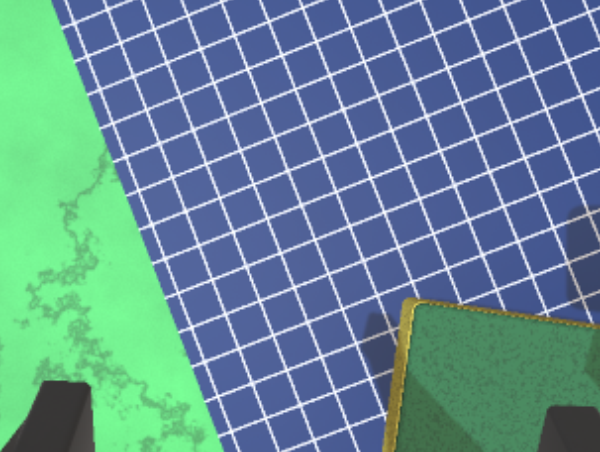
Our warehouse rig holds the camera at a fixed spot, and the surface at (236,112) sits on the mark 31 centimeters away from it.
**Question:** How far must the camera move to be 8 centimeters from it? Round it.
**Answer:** 23 centimeters

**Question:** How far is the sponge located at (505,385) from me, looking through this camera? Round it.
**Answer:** 28 centimeters

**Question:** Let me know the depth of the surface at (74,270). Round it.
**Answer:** 31 centimeters

